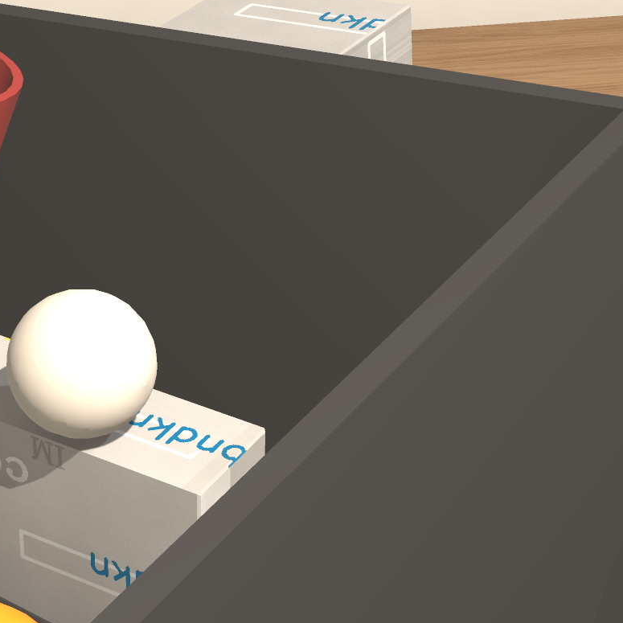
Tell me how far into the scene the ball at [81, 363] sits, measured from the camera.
~0.58 m

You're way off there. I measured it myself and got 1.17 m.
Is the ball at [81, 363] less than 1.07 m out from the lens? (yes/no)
no

